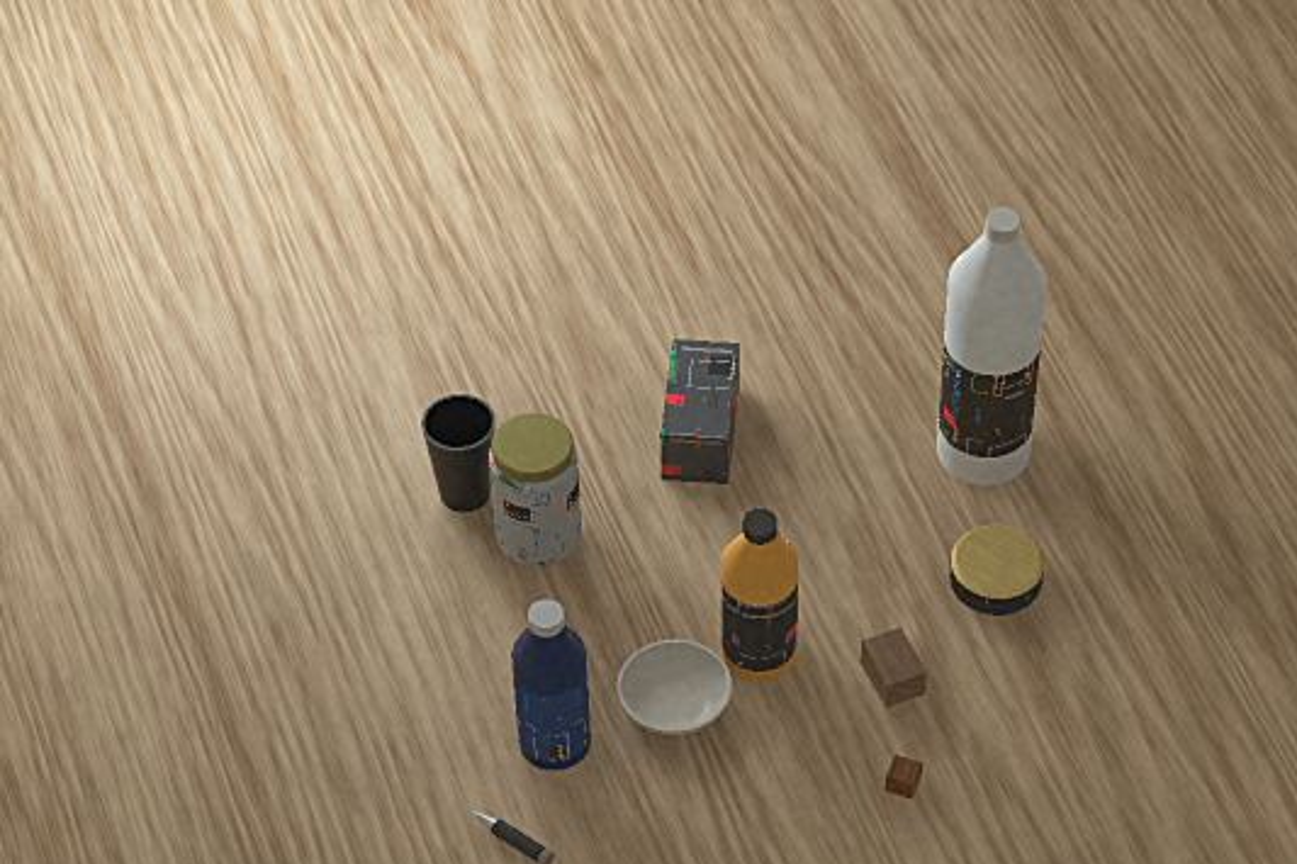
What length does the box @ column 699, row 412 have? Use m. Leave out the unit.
0.13
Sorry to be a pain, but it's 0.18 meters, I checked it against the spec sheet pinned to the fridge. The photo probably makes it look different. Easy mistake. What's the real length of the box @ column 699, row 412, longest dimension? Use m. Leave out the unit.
0.18
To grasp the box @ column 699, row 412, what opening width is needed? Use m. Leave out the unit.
0.09
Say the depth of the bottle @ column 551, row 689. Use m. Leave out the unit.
4.02
